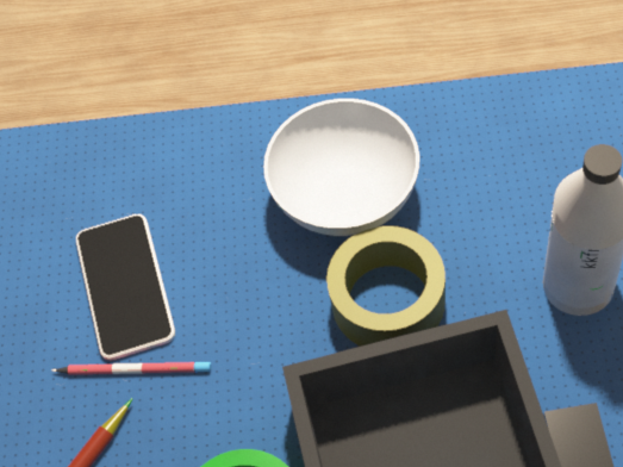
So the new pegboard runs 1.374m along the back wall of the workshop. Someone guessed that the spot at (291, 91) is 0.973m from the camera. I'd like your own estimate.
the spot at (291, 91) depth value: 2.042m
